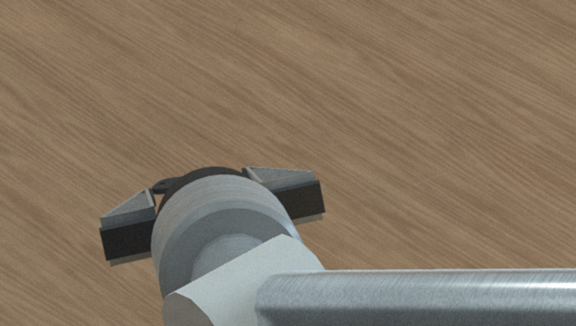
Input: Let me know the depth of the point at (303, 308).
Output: Roughly 816 mm.
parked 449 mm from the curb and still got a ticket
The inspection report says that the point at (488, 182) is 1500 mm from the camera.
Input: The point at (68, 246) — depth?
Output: That's 1435 mm.
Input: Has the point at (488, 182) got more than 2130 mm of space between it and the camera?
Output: nope
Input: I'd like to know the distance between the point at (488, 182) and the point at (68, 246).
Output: Straight line: 325 mm.
